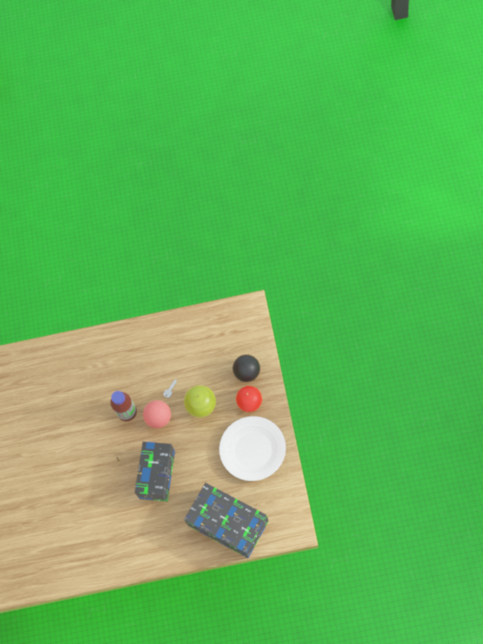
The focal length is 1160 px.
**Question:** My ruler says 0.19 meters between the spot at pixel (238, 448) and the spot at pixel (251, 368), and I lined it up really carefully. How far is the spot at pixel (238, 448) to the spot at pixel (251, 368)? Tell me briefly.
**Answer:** From the spot at pixel (238, 448) to the spot at pixel (251, 368) it is 0.19 meters.

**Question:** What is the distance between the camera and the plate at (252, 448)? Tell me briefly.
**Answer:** Seen from the camera, the plate at (252, 448) lies at a depth of 2.7 meters.

